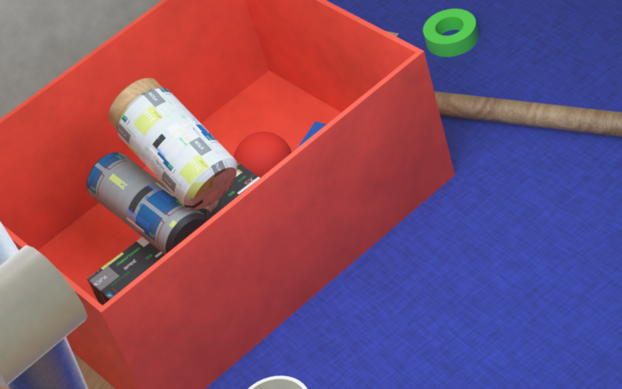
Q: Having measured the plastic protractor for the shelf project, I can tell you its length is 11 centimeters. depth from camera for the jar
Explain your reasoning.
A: Physical size ≈ 13.7 cm
Endpoints: (122, 91), (221, 195)
Apparent size = √((221 - 122)² + (195 - 91)²) = 144 px
Focal length ≈ 1610 px
Distance from the camera = focal length · physical size / apparent size = 1610 · 13.7 / 144 = 153.2 cm
